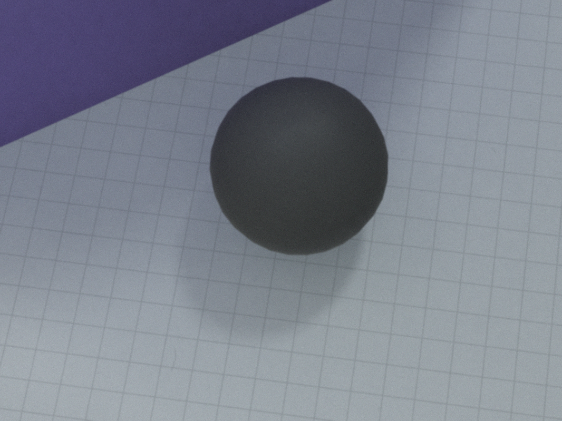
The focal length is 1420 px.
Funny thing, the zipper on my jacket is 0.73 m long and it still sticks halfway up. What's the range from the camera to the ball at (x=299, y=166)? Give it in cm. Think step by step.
Physical span ≈ 6.5 cm
Endpoints: (210, 166), (387, 166)
Apparent span = 387 − 210 = 177 px
Depth = focal length × physical span / apparent span = 1420 × 6.5 / 177 = 52.1 cm
